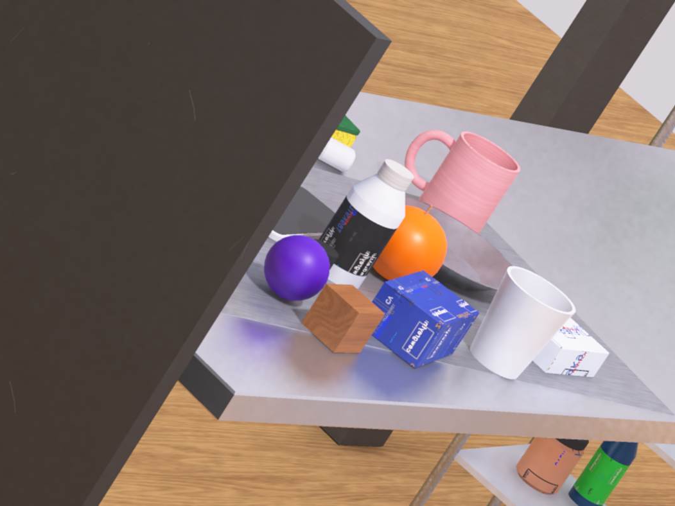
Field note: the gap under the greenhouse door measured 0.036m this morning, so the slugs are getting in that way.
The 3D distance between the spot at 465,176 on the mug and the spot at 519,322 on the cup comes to 0.3m.
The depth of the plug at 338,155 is 3.5m.
